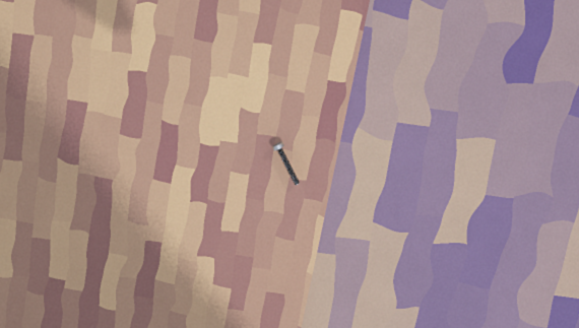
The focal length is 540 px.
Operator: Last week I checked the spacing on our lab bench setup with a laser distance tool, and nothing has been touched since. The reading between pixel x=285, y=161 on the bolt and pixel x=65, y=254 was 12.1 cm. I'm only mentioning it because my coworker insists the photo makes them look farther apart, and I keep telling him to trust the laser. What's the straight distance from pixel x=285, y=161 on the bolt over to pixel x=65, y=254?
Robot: 12.1 cm
